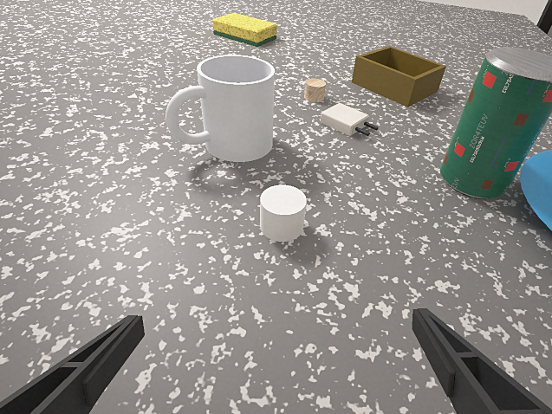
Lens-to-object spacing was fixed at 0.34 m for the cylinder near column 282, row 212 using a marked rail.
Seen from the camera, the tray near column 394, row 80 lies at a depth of 0.6 m.
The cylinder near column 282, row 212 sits 0.34 m from the camera.
